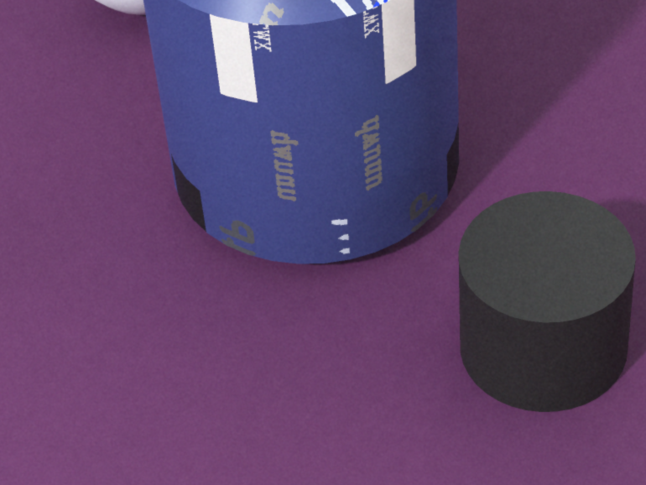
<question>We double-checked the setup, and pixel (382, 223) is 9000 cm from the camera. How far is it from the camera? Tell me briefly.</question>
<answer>9000 cm can't be right. It looks like about 45.5 cm.</answer>
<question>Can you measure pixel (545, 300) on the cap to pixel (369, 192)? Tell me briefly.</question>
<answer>Just about 5.3 cm.</answer>
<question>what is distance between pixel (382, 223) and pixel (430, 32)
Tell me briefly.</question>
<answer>Somewhere around 5.1 cm.</answer>
